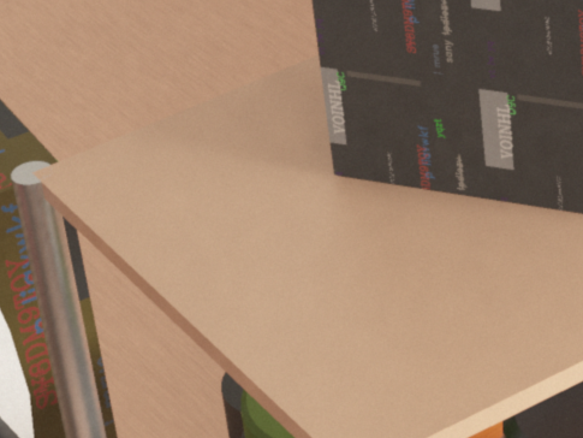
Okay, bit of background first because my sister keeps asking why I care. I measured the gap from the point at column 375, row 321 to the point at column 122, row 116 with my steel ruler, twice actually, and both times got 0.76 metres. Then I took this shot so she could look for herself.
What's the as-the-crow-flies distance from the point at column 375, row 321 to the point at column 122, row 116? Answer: 0.76 metres
